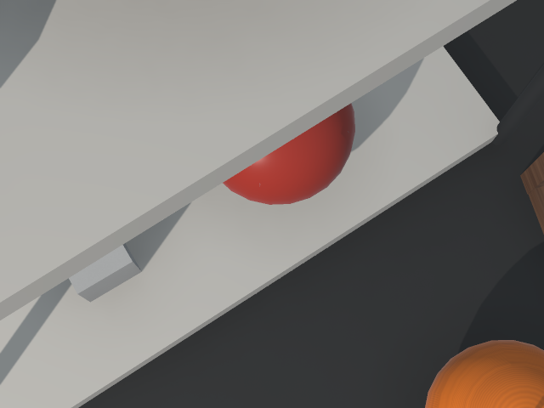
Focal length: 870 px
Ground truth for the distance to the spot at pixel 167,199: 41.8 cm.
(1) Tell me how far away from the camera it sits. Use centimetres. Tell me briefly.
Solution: The z-distance from the camera to the spot at pixel 167,199 is 41.8 centimeters.
